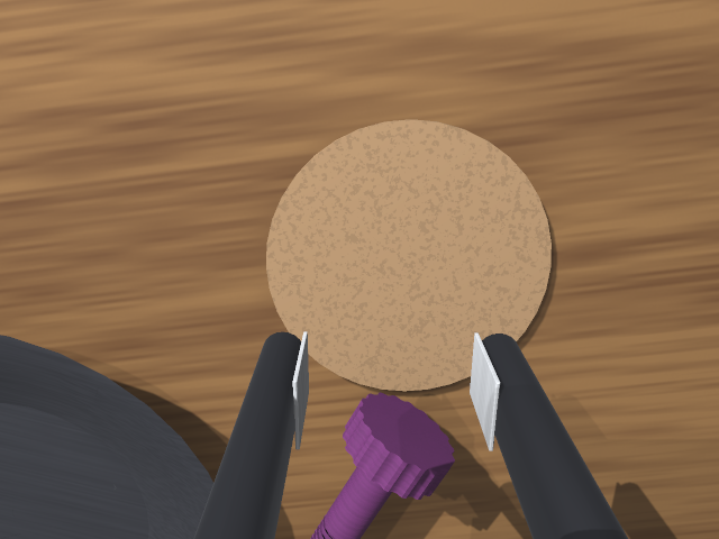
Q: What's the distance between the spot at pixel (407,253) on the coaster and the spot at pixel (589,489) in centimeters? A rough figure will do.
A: Around 12 centimeters.
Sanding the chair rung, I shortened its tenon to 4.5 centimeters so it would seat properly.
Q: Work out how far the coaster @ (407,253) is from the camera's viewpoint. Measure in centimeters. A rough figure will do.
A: Around 19 centimeters.
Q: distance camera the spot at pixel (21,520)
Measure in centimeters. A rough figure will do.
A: Around 23 centimeters.
